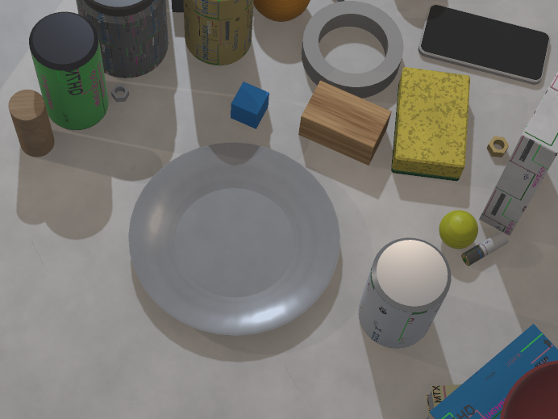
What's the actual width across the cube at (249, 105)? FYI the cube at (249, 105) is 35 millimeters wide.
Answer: 35 millimeters.
